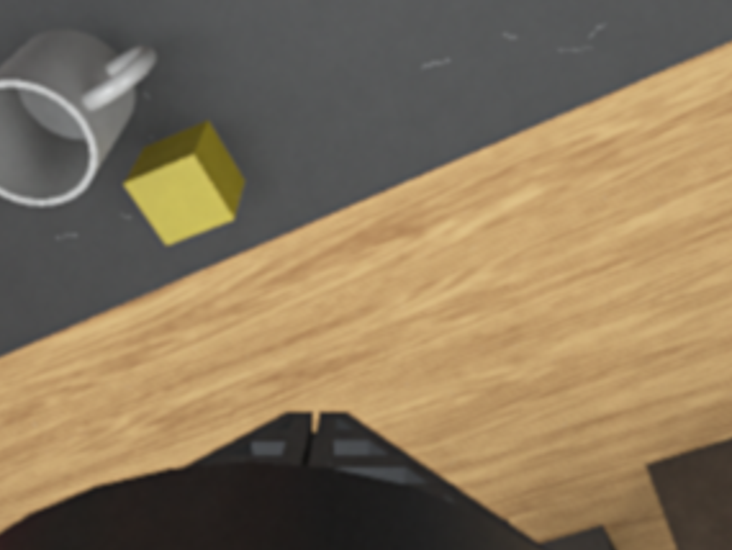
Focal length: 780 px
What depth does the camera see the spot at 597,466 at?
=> 168.7 centimetres.
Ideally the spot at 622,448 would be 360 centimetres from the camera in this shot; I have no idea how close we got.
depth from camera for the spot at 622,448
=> 165.4 centimetres.
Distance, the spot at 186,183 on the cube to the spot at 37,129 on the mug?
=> 10.6 centimetres.
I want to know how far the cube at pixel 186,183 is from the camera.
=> 46.2 centimetres.
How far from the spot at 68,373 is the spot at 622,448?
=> 112.8 centimetres.
